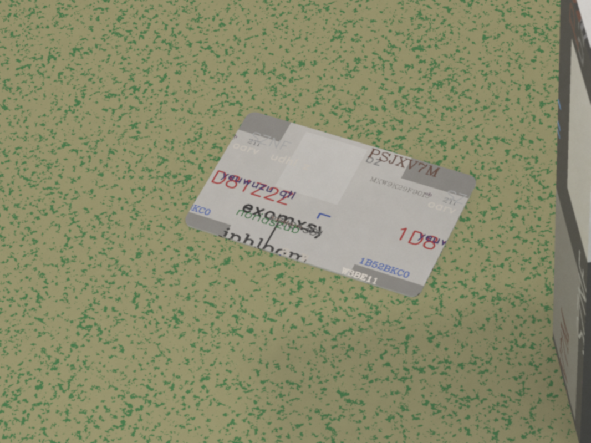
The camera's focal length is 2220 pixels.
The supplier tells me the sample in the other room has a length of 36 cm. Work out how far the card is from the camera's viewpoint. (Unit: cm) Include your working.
Actual size ≈ 8.6 cm
Edges: (216, 165), (448, 238)
Size in pixels = √((448 - 216)² + (238 - 165)²) = 243 px
Distance = focal length · actual size / size in pixels = 2220 · 8.6 / 243 = 78.6 cm
